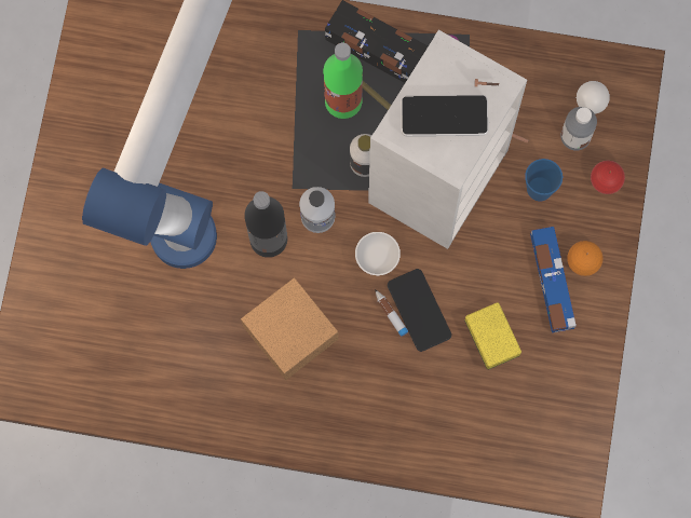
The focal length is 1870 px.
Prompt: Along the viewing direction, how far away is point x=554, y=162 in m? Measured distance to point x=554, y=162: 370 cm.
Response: 3.7

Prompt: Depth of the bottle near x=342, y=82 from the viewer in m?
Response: 3.62

